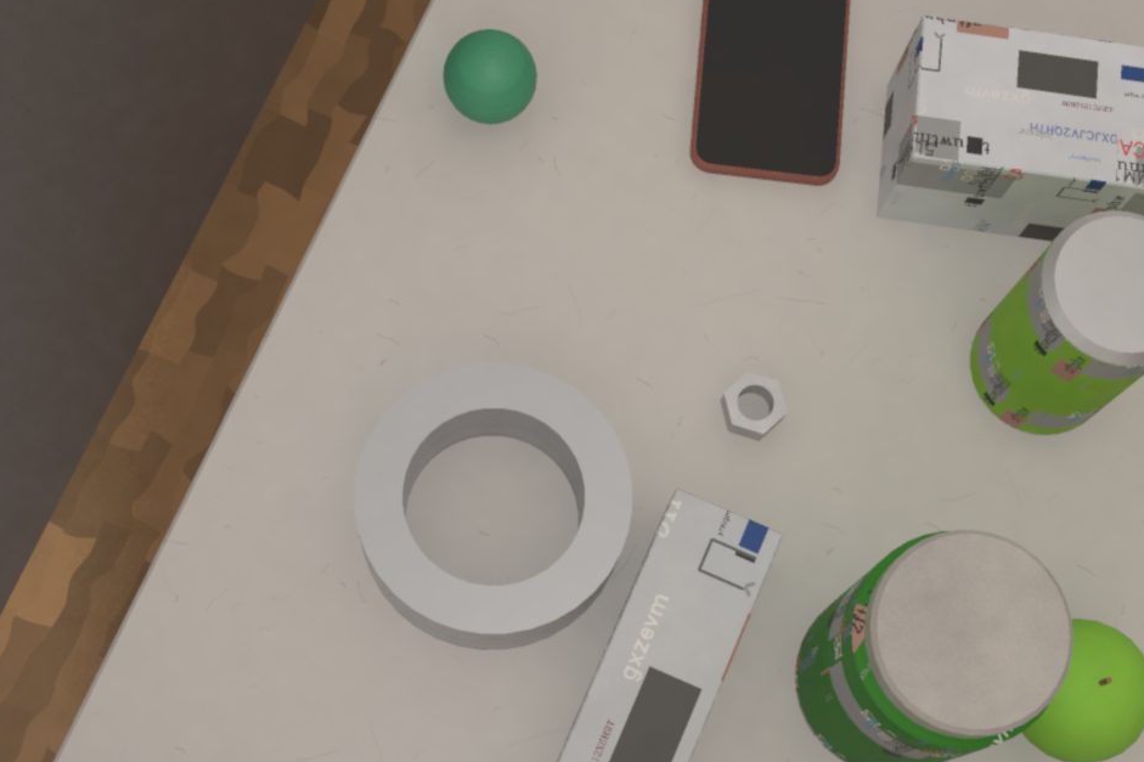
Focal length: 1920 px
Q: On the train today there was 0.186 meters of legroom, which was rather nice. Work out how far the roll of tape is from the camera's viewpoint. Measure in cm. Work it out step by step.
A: Actual span ≈ 11.5 cm
Edges: (354, 506), (631, 506)
Span in the image = 631 − 354 = 277 px
Depth = focal length × actual span ÷ span in the image = 1920 × 11.5 ÷ 277 = 79.7 cm
